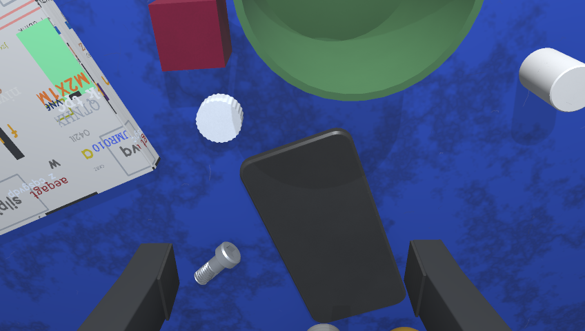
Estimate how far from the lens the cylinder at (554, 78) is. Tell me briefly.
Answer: Maybe 9in.
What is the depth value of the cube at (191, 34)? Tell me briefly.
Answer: Approximately 8.6in.
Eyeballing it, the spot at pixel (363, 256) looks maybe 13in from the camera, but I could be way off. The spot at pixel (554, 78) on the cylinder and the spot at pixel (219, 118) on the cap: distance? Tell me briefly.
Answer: About 7.3in.
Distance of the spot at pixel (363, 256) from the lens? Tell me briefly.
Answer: Depth: 12.7in.
